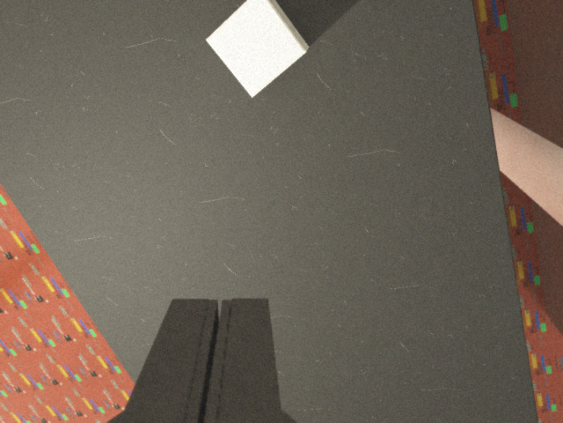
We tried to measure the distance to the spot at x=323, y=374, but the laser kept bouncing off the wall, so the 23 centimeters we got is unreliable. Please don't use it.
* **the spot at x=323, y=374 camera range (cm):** 55
